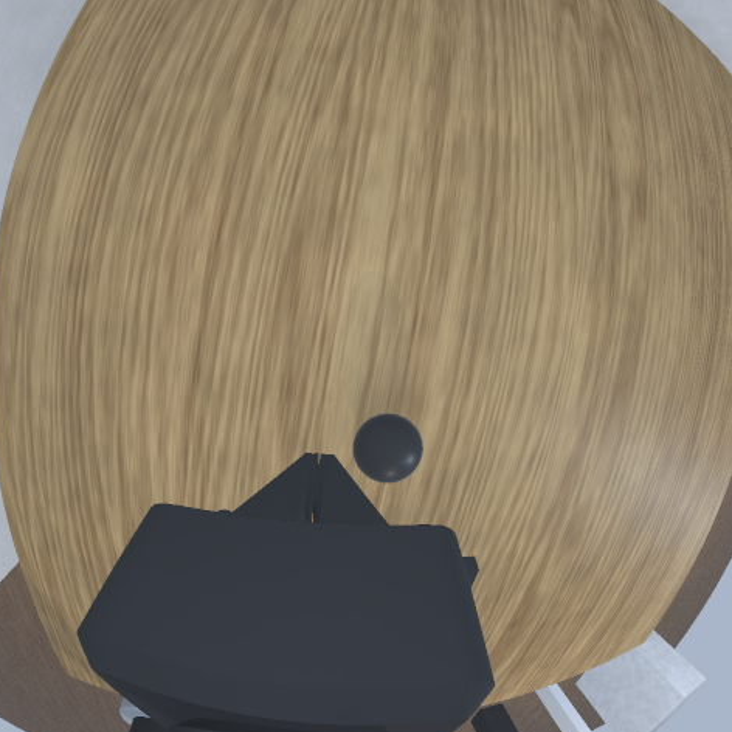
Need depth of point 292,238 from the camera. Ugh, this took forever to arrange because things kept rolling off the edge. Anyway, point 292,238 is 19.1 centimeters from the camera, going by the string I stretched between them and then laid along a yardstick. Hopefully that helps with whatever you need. 19.1 centimeters.
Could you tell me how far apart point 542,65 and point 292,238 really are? Roughly 23.9 centimeters.
